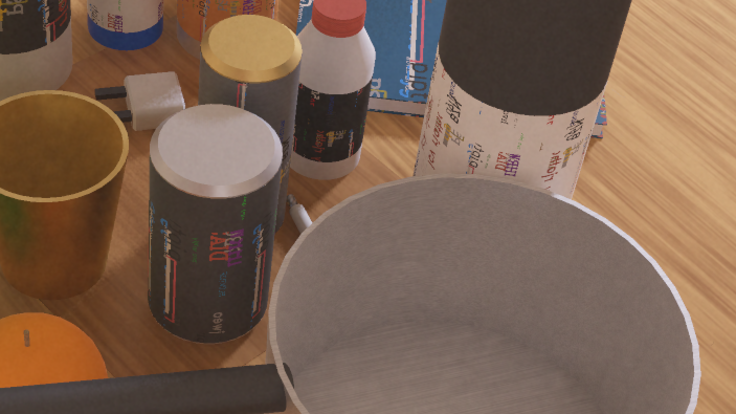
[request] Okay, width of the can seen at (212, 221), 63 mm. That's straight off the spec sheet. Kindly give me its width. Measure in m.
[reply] 0.063 metres
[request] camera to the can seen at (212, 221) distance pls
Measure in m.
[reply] 0.726 metres.
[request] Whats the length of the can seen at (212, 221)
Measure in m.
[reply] 0.131 metres.
